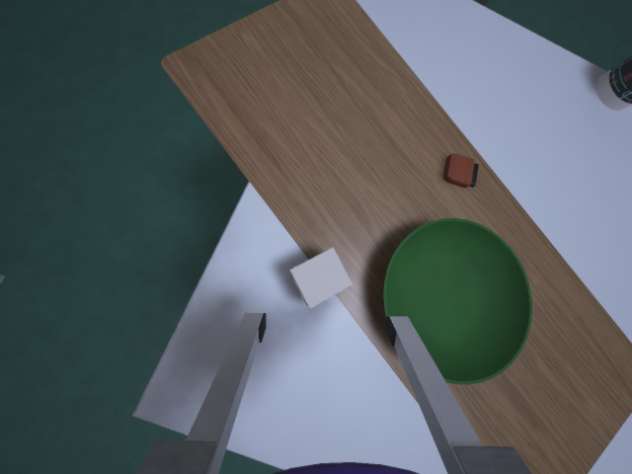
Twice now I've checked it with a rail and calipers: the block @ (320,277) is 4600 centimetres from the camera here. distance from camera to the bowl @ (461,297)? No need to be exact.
28 centimetres
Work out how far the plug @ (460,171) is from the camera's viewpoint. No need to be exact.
29 centimetres
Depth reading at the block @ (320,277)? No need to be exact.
4600 centimetres can't be right. It looks like about 21 centimetres.
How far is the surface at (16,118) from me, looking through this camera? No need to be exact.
94 centimetres
